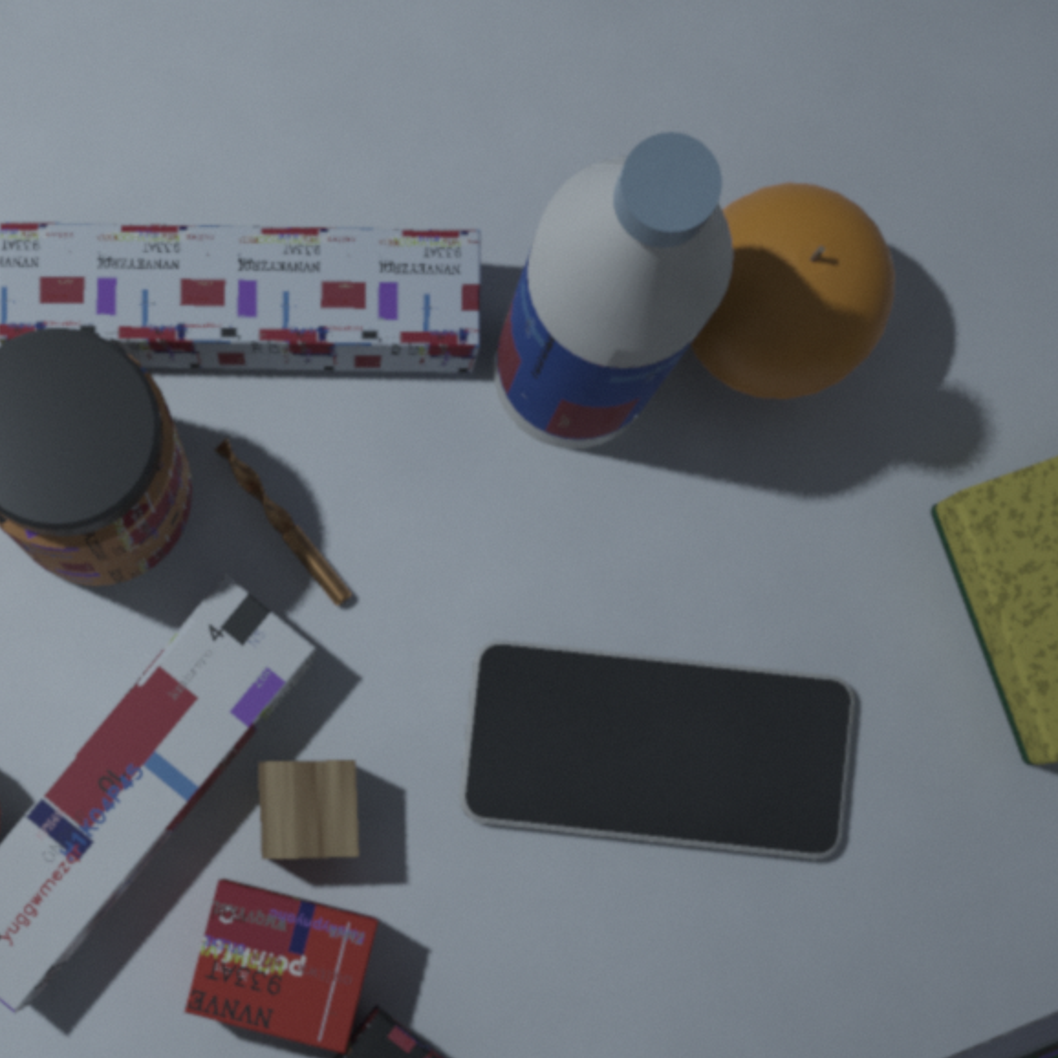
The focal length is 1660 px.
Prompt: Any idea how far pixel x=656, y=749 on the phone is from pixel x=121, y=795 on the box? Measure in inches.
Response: 8.4 inches

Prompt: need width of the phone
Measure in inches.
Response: 2.9 inches

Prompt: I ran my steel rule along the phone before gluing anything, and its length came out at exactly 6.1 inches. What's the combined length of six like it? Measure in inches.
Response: 36.6 inches

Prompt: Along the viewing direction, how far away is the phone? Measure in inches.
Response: 26.5 inches

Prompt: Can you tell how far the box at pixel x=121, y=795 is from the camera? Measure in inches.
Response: 25.4 inches

